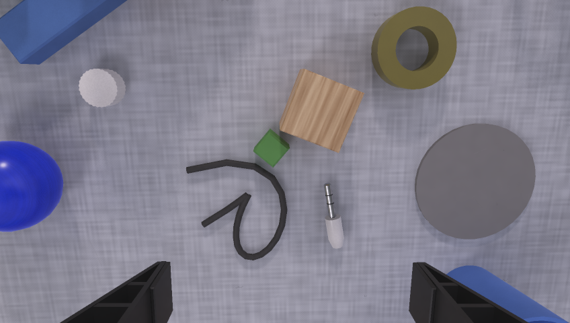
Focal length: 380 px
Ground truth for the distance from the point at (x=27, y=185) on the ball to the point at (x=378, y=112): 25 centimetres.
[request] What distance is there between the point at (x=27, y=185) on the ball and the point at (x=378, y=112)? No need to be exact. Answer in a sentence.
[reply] The distance from the point at (x=27, y=185) on the ball to the point at (x=378, y=112) is 25 centimetres.
